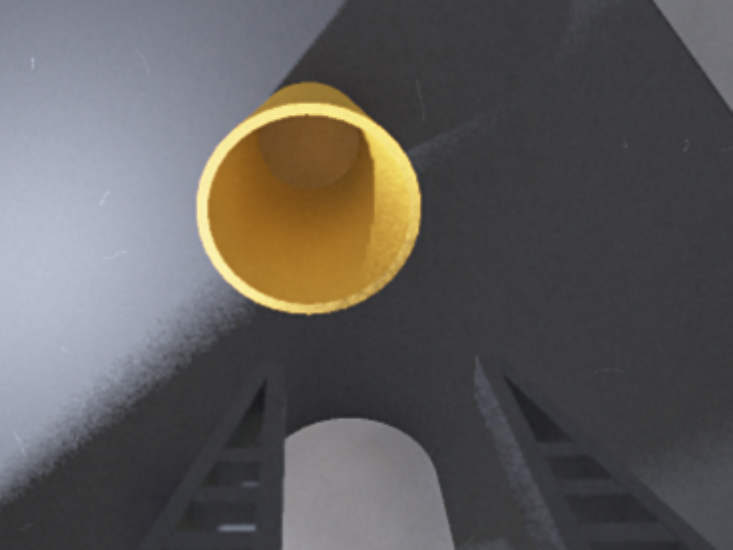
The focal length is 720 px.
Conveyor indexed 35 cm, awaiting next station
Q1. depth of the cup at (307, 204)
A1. Relative to the camera, the cup at (307, 204) sits at a depth of 28.1 cm.

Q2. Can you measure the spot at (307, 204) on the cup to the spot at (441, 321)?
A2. Taking depth into account, the spot at (307, 204) on the cup and the spot at (441, 321) are 8.8 cm apart.

